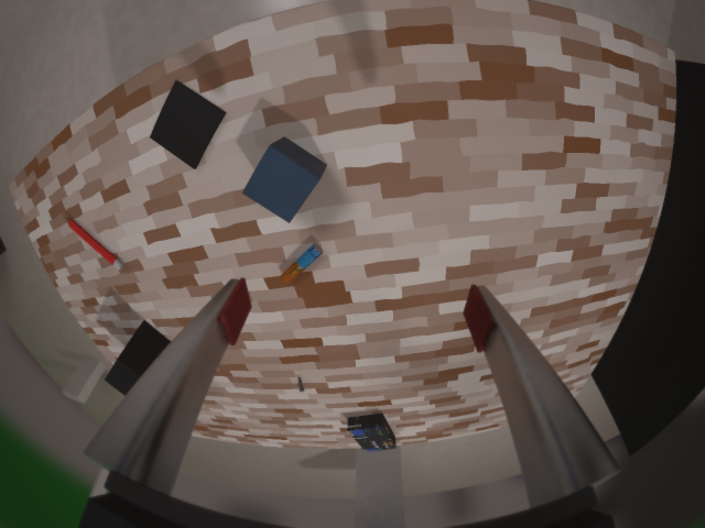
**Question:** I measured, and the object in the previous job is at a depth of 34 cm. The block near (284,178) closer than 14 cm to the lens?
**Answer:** No.

